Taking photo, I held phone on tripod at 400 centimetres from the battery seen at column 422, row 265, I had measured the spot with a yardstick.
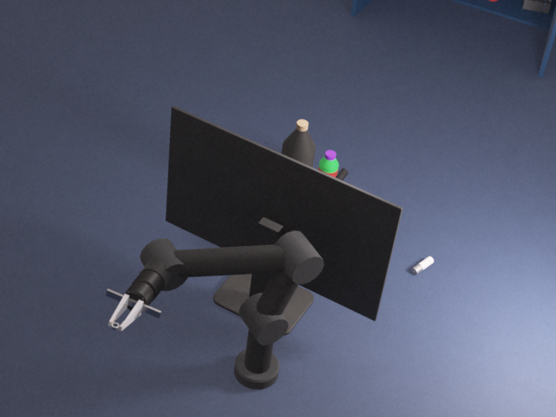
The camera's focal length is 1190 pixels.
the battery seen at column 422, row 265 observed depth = 400 centimetres
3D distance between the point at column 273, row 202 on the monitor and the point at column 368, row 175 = 87 centimetres
